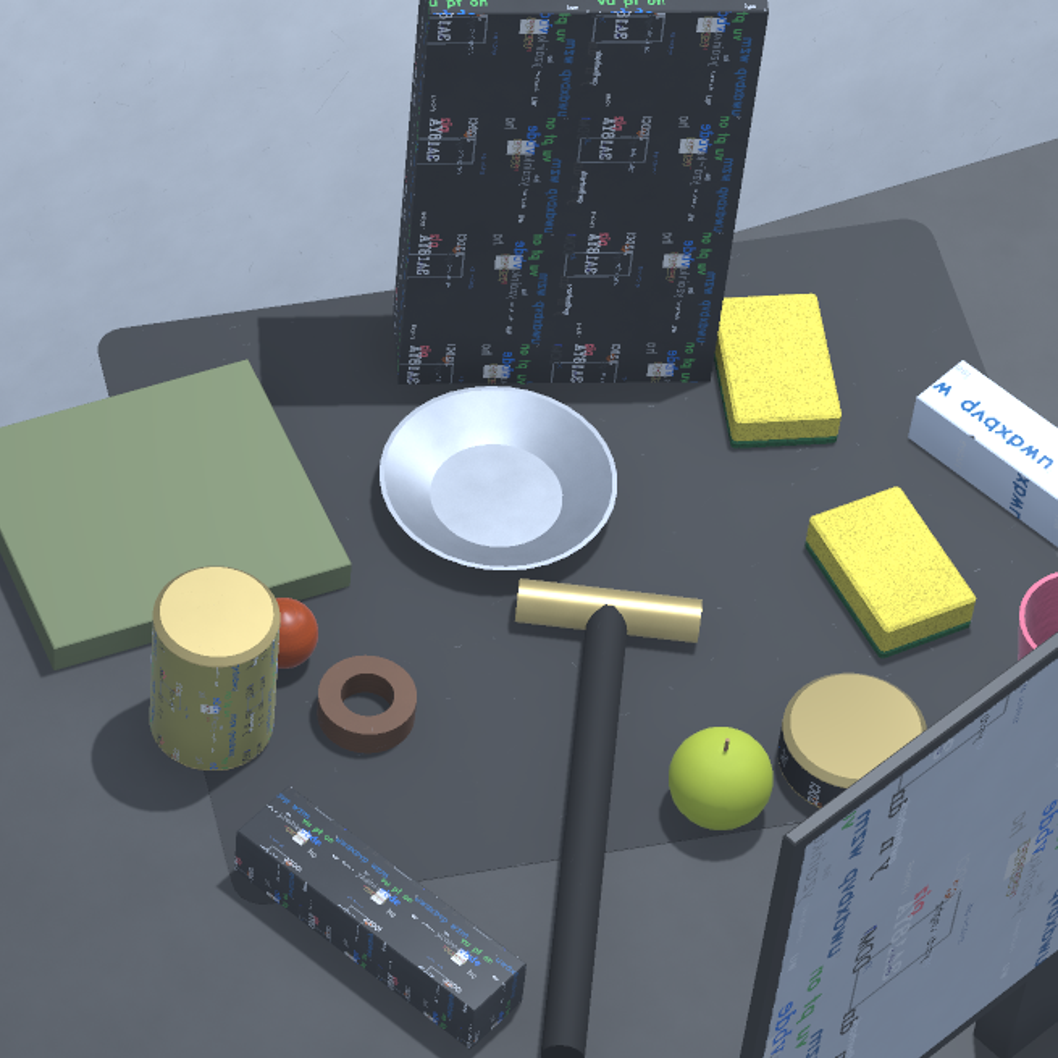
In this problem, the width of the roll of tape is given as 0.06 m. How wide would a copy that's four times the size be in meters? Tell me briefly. It works out to 0.24 m.
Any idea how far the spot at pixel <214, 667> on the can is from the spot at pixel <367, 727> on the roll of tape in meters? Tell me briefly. I get 0.13 m.
